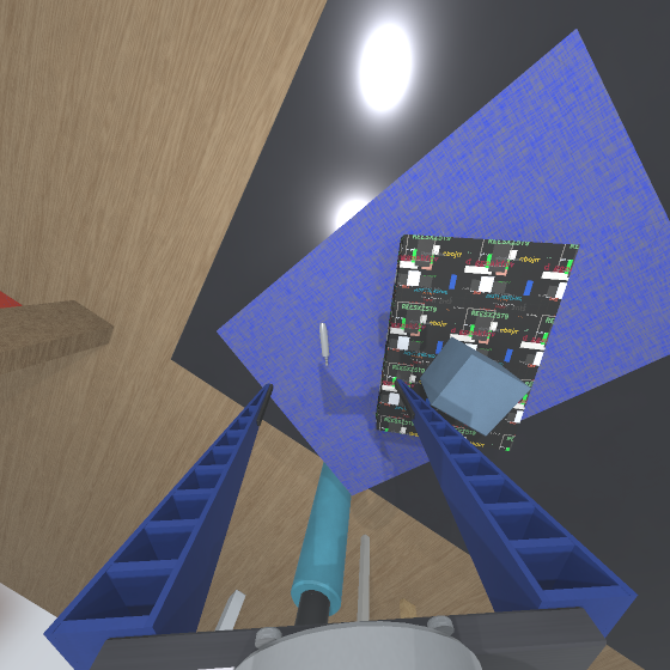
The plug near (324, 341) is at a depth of 29.9 centimeters.
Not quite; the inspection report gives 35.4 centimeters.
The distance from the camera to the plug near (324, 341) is 35.4 centimeters.
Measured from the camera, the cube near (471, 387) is 24.1 centimeters away.
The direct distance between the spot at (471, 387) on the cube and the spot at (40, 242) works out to 250.2 centimeters.
